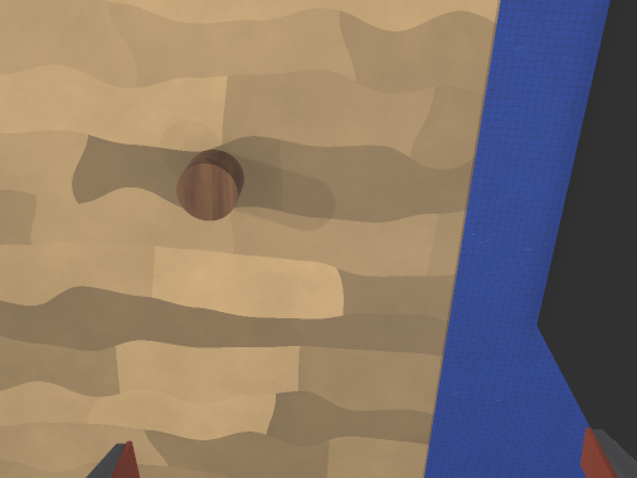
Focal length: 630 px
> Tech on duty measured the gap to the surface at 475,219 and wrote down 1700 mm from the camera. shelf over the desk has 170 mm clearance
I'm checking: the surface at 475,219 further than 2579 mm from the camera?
No.
